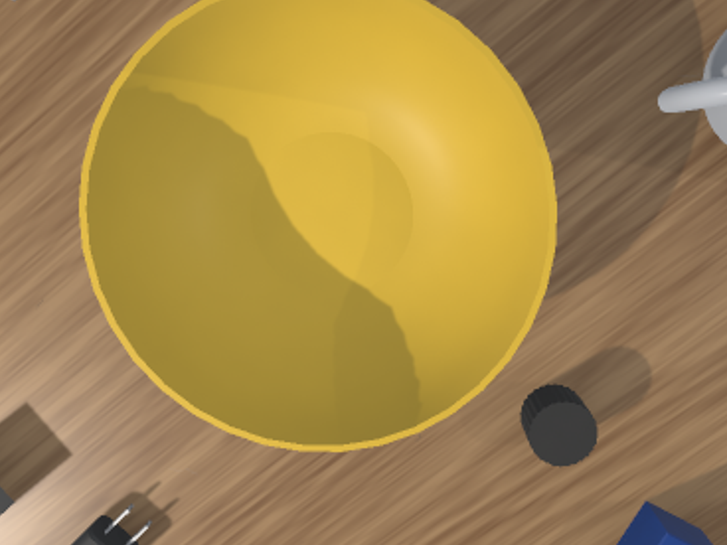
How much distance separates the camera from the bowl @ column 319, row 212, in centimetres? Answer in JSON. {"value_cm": 35.5}
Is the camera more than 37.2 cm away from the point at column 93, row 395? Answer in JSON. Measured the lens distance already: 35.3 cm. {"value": false}
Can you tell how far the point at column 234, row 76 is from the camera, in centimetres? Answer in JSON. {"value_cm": 30.3}
